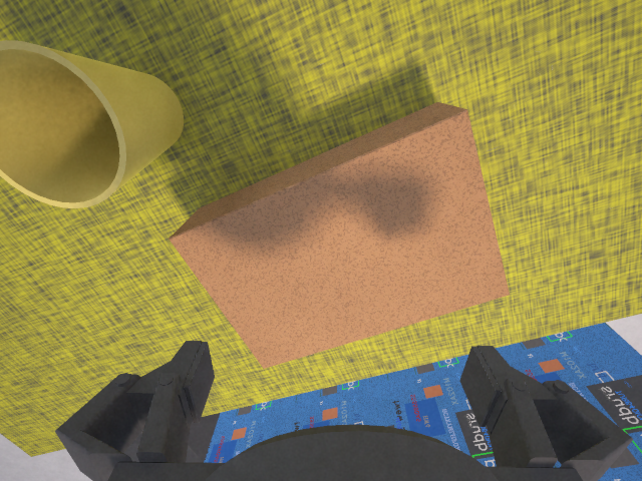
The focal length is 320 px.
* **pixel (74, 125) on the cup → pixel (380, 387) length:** 0.713 metres.
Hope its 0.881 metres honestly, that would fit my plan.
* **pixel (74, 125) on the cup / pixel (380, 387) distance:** 0.713 metres.
